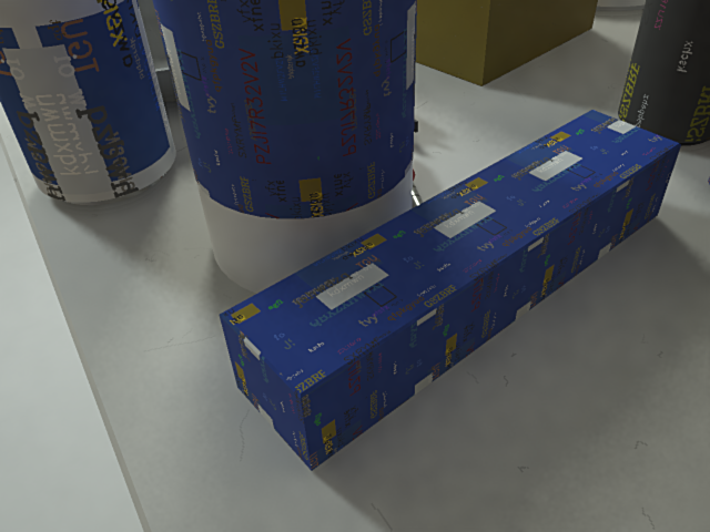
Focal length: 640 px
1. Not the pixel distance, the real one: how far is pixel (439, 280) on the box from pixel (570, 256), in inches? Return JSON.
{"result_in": 2.7}
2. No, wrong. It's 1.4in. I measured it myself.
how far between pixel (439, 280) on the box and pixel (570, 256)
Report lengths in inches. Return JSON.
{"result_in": 1.4}
